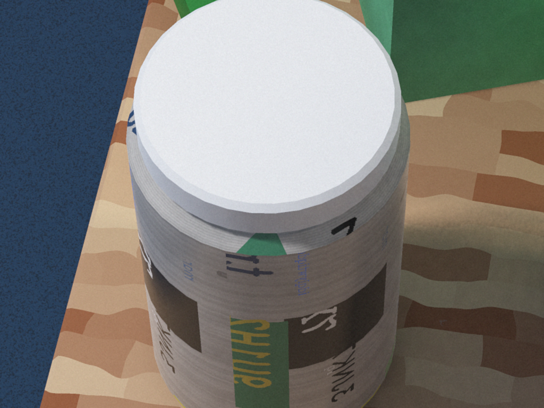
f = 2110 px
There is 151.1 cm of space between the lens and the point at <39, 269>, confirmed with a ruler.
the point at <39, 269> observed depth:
151.1 cm
